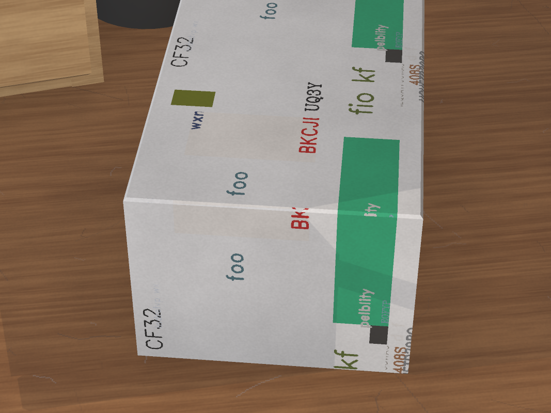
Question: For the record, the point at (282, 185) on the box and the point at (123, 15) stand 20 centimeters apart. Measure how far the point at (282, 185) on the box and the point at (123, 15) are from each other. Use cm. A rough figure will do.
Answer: 20 centimeters

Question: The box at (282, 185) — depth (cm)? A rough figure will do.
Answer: 36 centimeters

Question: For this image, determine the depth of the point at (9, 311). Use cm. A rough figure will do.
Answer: 41 centimeters

